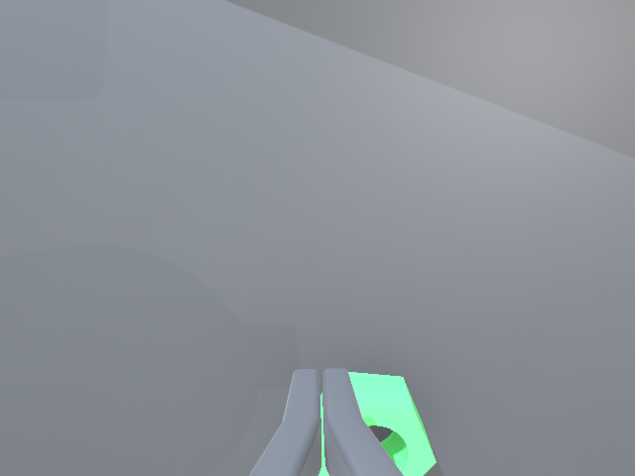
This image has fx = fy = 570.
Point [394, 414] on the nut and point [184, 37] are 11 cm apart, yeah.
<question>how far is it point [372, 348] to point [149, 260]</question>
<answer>It comes to 6.8 cm.</answer>
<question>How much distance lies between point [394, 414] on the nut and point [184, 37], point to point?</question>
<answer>Straight line: 11 cm.</answer>
